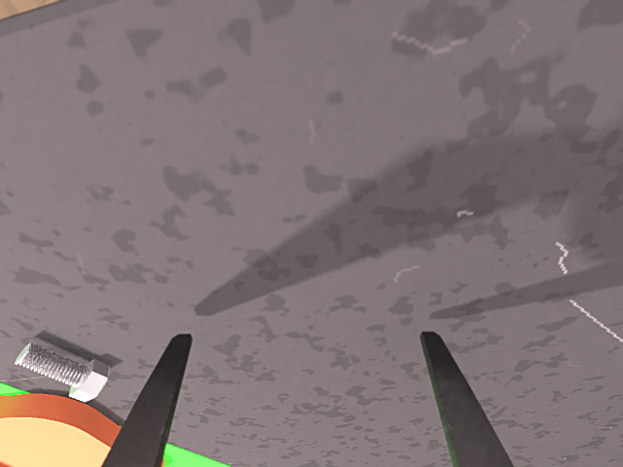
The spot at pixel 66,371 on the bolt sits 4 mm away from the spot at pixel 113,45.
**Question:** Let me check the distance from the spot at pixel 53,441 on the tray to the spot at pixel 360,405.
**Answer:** about 163 mm

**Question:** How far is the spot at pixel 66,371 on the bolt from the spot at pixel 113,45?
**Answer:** About 119 mm, going by the photo. Is 4 mm a typo?

